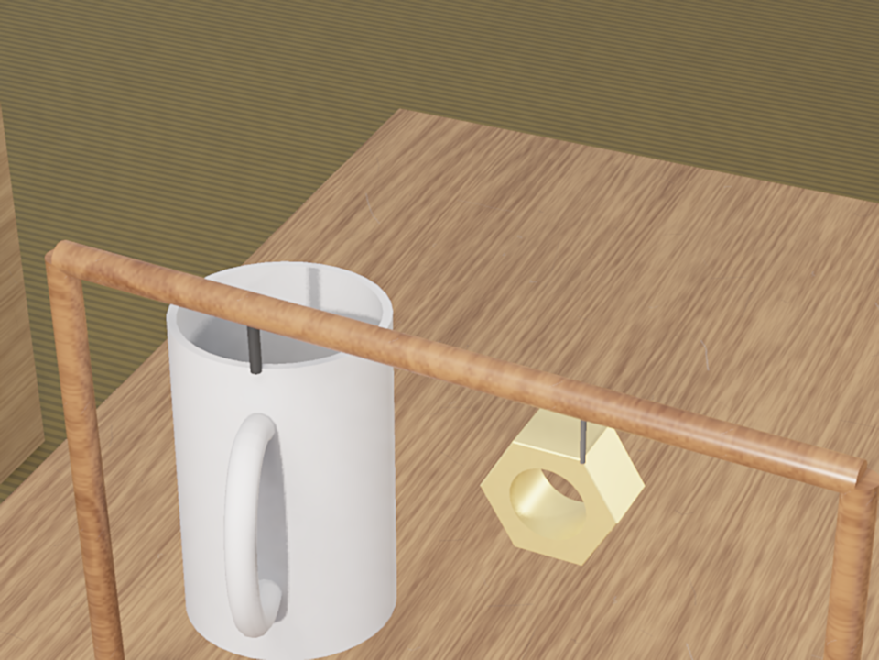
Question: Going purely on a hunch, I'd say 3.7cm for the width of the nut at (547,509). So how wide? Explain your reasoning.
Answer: Distance from the camera: about 67.1 cm
Edge pixels: (509, 446), (614, 525)
Apparent span = sqrt((614 - 509)^2 + (525 - 446)^2) = 131 px
Focal length: about 2310 px
True span = distance from the camera * apparent span / focal length = 67.1 * 131 / 2310 = 3.8 cm
